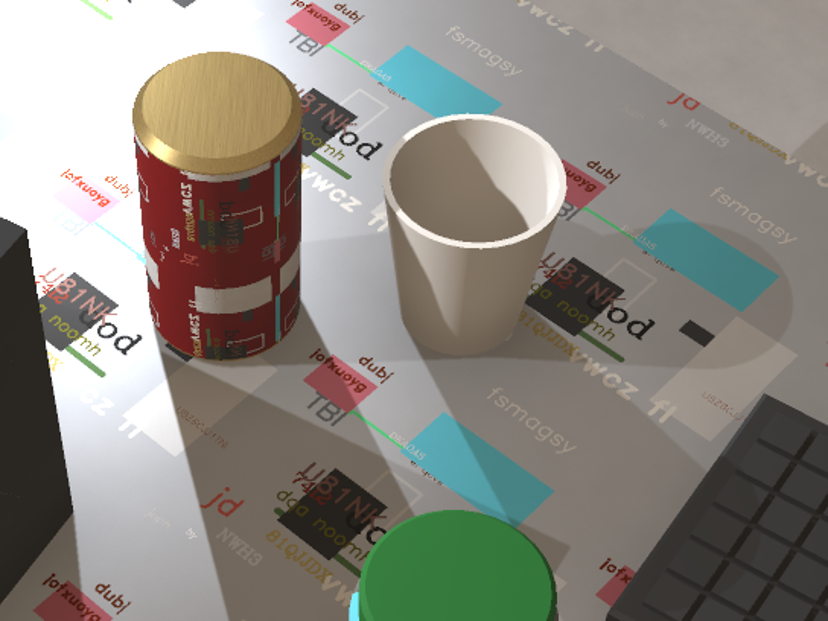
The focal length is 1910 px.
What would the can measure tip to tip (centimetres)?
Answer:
13.1 cm.
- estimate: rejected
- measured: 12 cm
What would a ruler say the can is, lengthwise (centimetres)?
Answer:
12 cm.
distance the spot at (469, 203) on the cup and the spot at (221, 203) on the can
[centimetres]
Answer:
12.5 cm.
